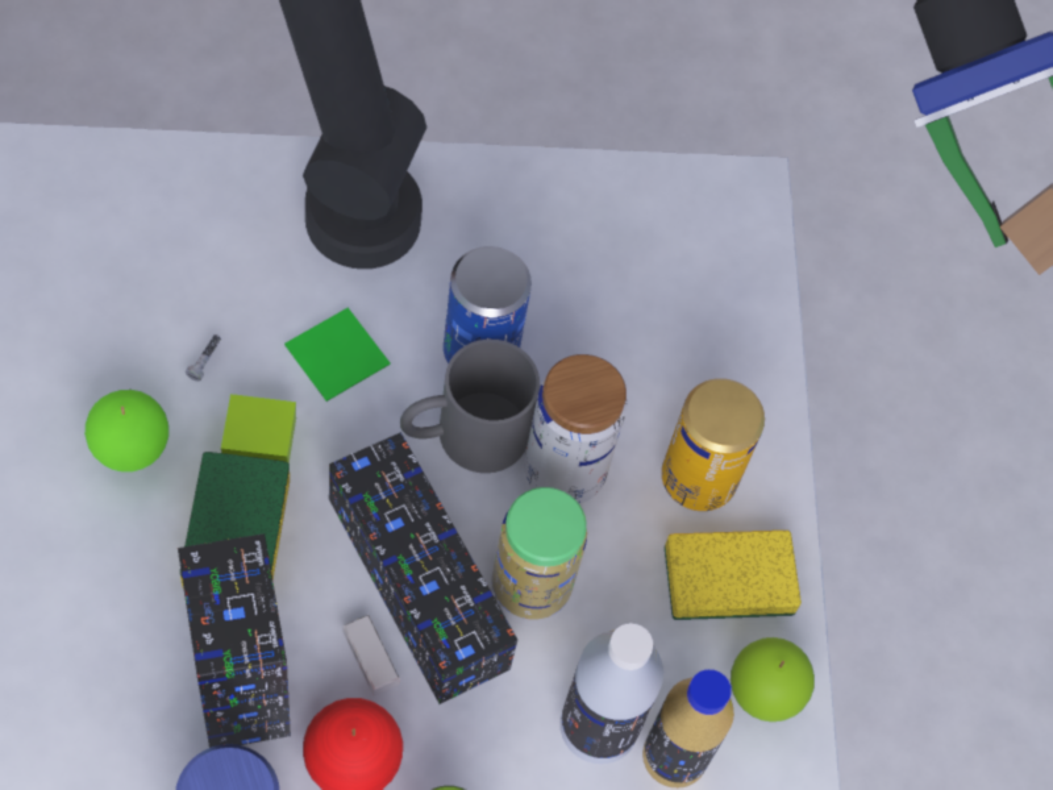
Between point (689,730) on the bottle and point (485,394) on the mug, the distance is 0.38 m.
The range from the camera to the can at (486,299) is 1.59 m.
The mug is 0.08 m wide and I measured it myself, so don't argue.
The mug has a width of 0.08 m.
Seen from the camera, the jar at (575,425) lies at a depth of 1.45 m.
